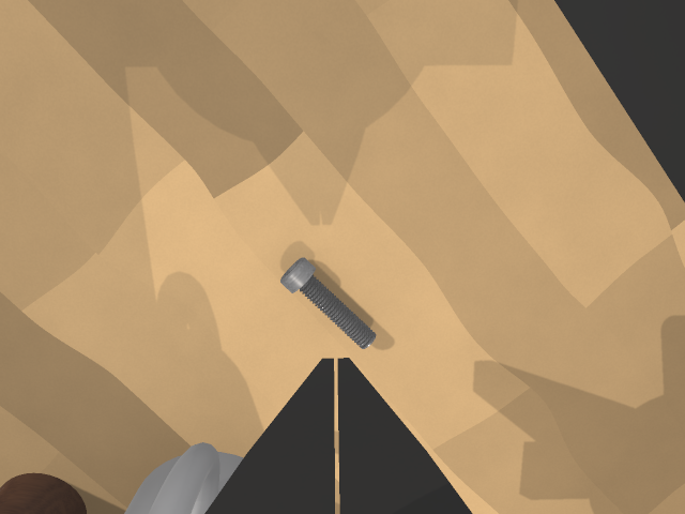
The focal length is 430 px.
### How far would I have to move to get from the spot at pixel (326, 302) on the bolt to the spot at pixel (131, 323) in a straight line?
0.076 m

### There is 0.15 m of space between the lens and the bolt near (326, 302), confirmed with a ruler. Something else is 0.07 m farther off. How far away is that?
0.22 m

